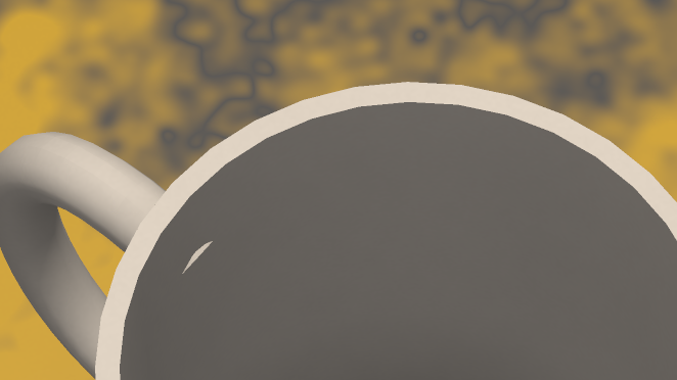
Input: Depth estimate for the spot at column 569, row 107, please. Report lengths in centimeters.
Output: around 45.9 centimetres
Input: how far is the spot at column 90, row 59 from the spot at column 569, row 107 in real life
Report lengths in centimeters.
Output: around 8.4 centimetres
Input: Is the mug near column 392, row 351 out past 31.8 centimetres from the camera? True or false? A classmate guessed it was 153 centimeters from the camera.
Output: true
